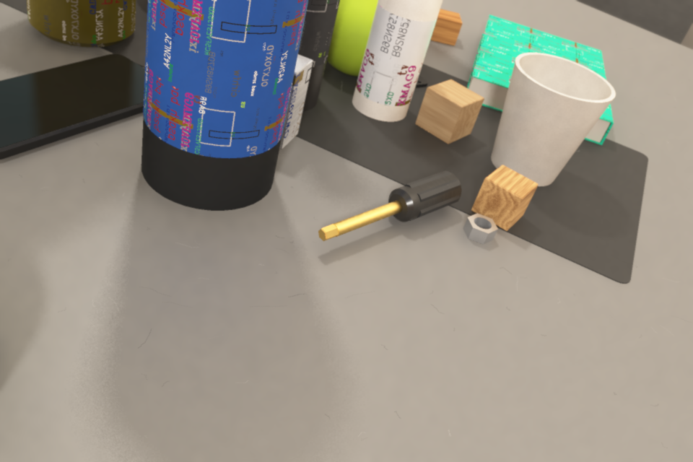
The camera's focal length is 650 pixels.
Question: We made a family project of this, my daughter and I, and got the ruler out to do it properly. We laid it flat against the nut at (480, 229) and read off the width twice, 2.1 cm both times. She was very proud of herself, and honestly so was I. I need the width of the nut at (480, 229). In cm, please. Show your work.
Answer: Physical size = 2.1 cm, as given
So the width is 2.1 cm.
